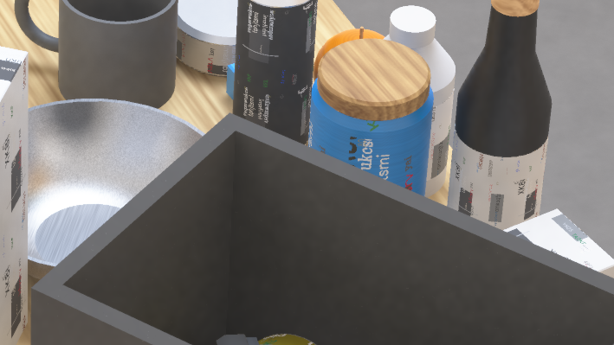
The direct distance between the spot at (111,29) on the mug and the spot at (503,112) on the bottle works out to 0.31 m.
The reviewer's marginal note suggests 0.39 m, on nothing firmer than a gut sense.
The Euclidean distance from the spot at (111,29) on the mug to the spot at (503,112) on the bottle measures 0.31 m.
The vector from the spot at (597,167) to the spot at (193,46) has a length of 1.43 m.
